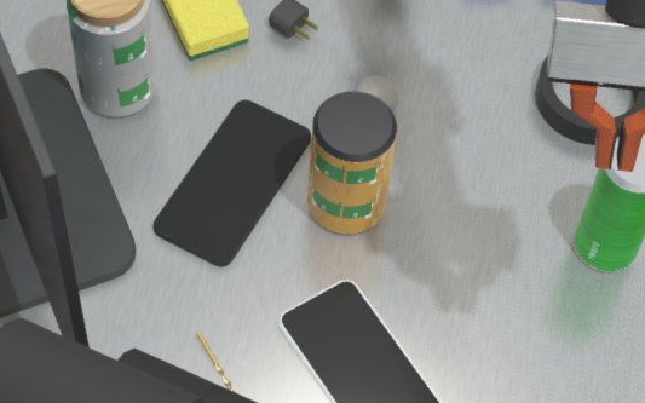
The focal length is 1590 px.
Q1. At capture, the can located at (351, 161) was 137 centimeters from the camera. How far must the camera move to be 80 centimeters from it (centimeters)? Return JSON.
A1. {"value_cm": 57}

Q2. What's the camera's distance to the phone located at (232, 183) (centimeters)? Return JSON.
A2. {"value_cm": 150}

